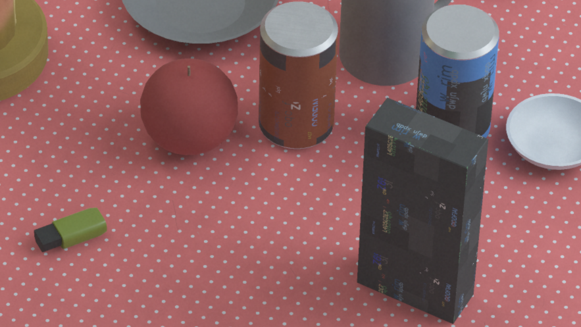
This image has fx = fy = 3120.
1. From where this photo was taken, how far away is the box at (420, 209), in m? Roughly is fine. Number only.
2.5
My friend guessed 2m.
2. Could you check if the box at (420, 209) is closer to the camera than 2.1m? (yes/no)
No
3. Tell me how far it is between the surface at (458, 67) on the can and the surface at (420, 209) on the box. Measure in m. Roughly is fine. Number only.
0.2
